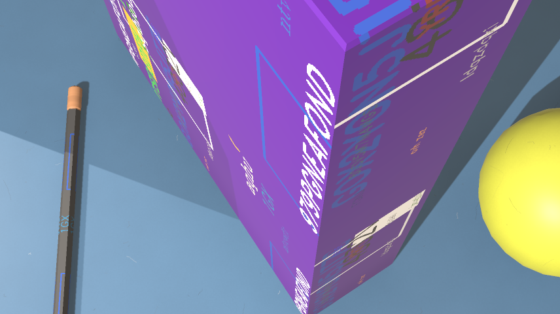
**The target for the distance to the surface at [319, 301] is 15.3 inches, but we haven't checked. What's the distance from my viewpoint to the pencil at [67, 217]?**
15.1 inches

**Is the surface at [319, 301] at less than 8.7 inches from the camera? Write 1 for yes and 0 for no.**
0

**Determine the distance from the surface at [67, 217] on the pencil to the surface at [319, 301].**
5.4 inches

